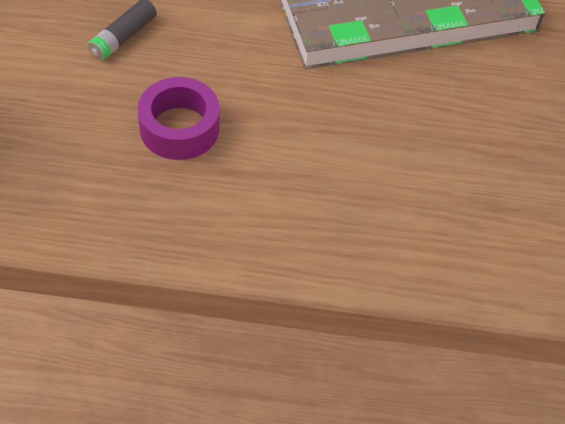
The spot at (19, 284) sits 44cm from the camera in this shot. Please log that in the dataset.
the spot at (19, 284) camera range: 44cm
